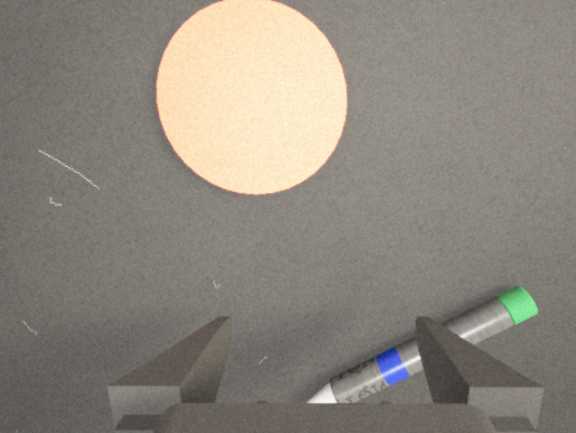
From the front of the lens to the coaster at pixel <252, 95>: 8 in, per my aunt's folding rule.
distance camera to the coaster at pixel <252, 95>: 8 in
